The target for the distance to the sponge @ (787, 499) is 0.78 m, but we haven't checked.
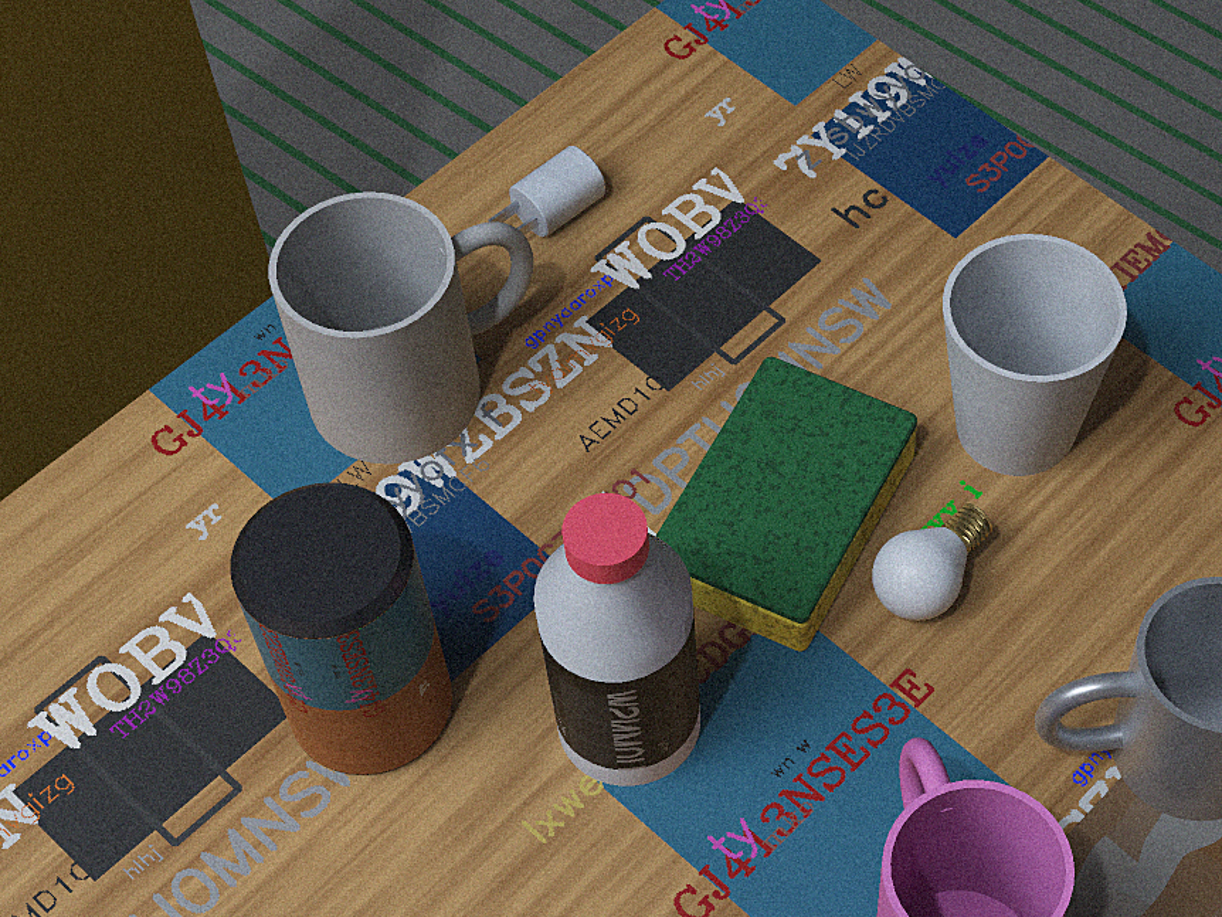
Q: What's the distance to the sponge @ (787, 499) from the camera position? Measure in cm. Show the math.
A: Actual span ≈ 11.7 cm
Opposite edges: (718, 616), (846, 385)
Apparent span = sqrt((846 - 718)^2 + (616 - 385)^2) = 264 px
Focal length ≈ 2270 px
Depth = focal length * actual span / apparent span = 2270 * 11.7 / 264 = 100.6 cm
